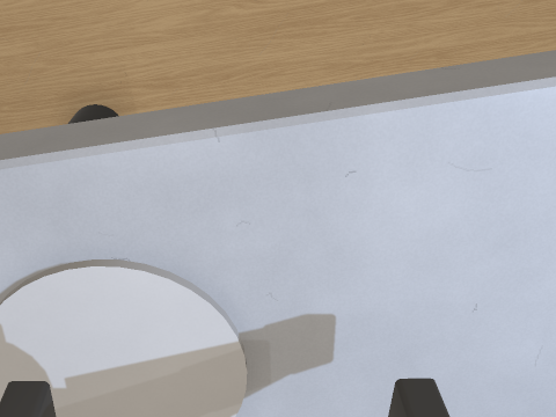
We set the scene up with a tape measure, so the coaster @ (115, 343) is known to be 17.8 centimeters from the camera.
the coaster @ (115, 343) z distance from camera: 17.8 centimeters.
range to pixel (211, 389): 19 centimeters.
